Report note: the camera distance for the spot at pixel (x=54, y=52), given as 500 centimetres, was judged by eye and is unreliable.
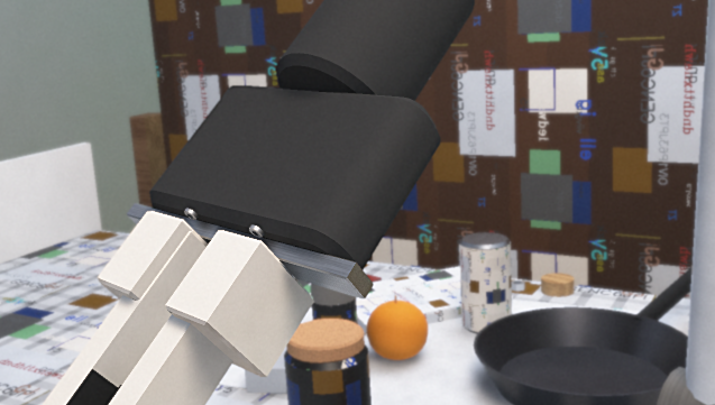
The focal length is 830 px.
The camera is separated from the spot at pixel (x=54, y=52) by 393.3 centimetres.
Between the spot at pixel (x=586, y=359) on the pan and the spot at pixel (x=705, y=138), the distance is 51.5 centimetres.
